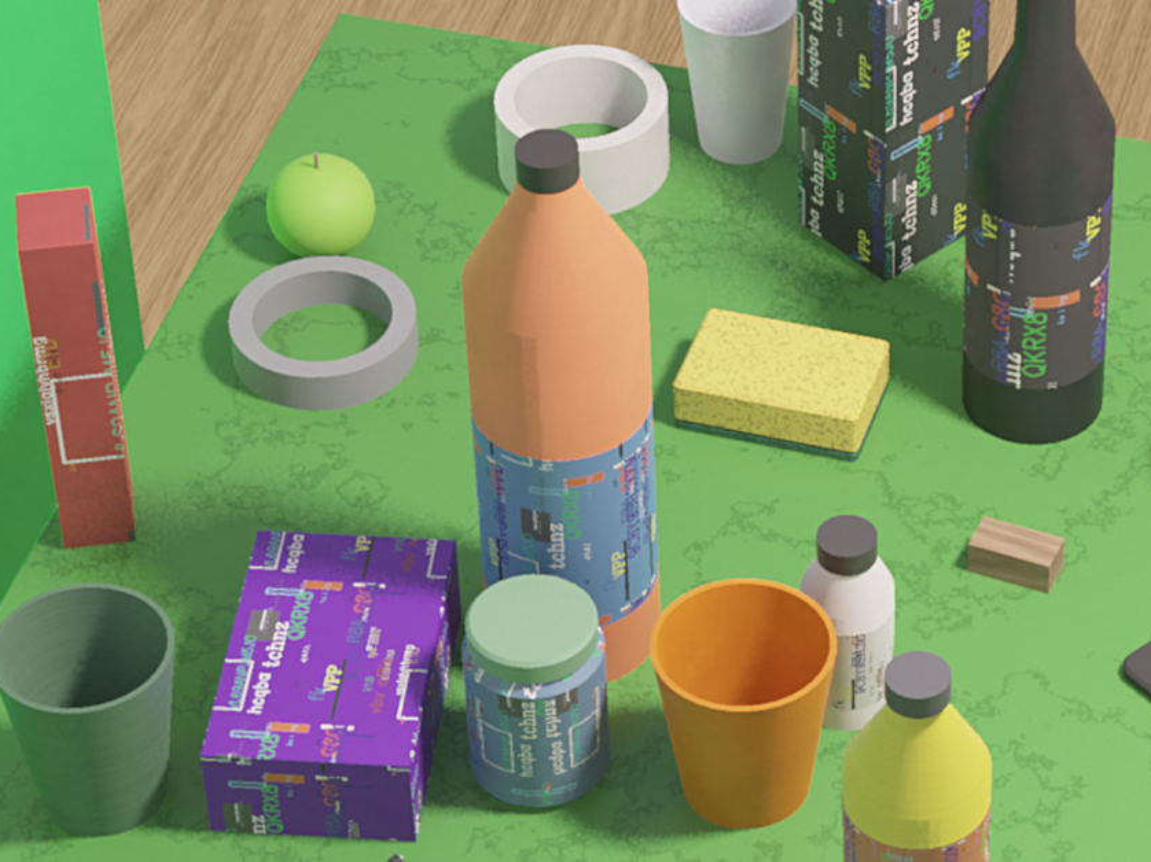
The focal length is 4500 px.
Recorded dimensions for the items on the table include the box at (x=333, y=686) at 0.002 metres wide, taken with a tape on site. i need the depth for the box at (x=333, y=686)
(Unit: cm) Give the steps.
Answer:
0.002 metres can't be right, so I'll go by the picture.
Real size ≈ 10.8 cm
Edge pixels: (224, 663), (442, 707)
Size in pixels = √((442 - 224)² + (707 - 663)²) = 222 px
Distance from the camera = focal length · real size / size in pixels = 4500 · 10.8 / 222 = 218.9 cm
